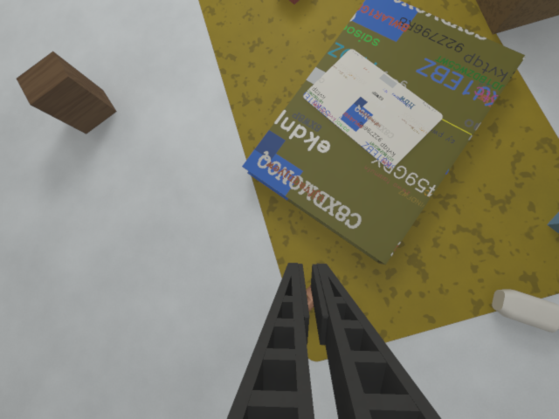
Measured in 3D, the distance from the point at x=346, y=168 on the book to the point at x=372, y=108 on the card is 0.05 metres.
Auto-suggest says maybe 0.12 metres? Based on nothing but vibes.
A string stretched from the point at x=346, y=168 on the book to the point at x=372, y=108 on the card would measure 0.05 metres.
